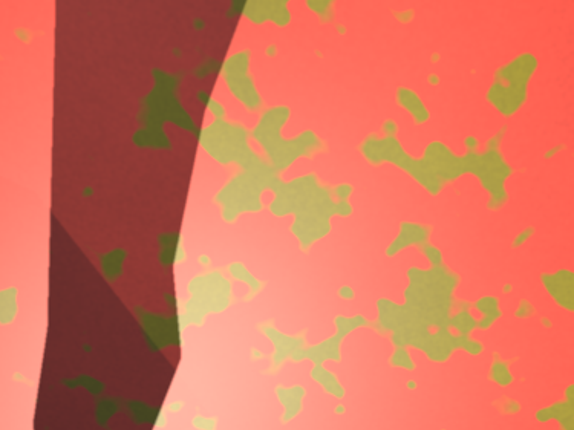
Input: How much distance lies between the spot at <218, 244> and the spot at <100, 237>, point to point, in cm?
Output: 1.5 centimeters
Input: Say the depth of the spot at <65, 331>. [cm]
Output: 11.5 centimeters
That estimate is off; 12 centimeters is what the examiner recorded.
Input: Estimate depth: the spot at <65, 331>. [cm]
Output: 12 centimeters
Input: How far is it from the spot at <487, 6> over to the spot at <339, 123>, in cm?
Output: 2.3 centimeters
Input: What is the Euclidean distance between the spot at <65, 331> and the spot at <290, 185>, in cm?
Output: 3.7 centimeters
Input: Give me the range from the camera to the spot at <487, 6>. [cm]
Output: 9.9 centimeters
